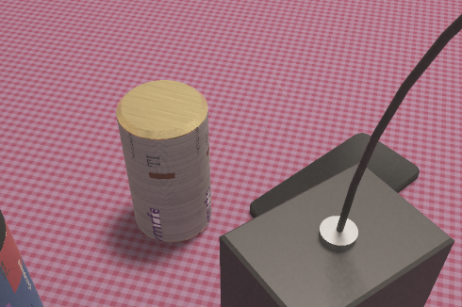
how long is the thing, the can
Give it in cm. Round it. 13
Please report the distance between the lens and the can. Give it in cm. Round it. 41
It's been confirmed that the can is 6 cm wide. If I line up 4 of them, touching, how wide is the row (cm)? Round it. 24
